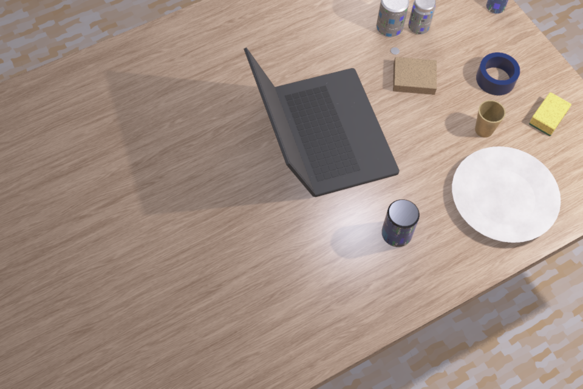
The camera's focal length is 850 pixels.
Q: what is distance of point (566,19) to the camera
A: 3.39 m.
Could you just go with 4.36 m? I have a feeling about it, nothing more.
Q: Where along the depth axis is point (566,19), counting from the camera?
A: 3.39 m.
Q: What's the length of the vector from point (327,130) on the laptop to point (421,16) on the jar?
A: 0.41 m.
